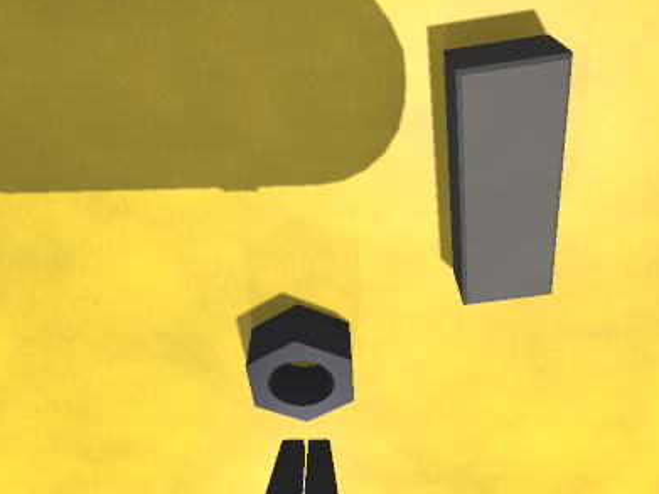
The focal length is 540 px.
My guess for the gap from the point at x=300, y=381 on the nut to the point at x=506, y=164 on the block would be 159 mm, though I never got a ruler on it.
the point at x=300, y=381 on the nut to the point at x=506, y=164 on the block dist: 121 mm
